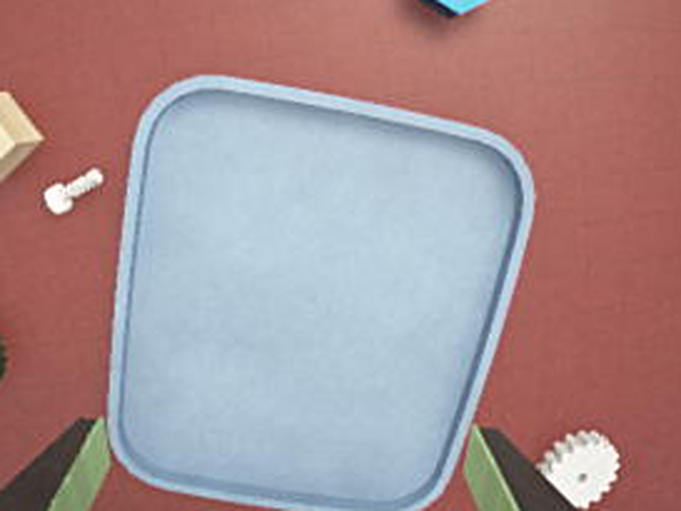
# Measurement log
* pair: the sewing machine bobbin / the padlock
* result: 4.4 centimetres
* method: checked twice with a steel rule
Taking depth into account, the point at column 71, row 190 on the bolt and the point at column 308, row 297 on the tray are 11.2 centimetres apart.
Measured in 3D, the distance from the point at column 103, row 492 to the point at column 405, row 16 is 27.7 centimetres.
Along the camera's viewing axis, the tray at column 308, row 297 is 24.8 centimetres out.
